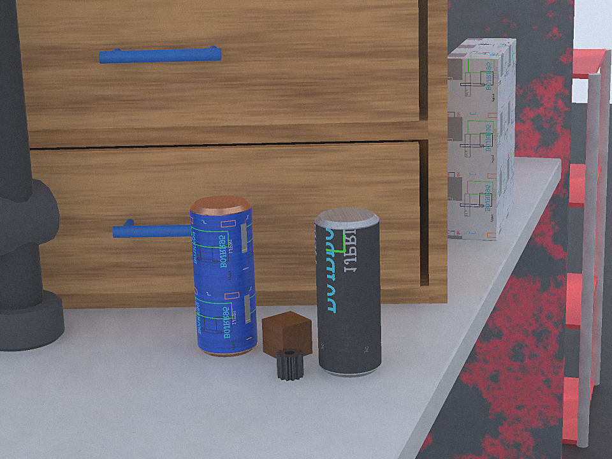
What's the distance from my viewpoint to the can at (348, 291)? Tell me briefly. Estimated at 101.2 centimetres.
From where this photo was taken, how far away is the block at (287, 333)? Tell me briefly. 107 centimetres from the camera.
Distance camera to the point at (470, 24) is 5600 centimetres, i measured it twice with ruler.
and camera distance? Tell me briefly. It looks closer to 176 centimetres, so I'd double-check that 5600 centimetres.
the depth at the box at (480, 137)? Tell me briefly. 136.9 centimetres, roughly.
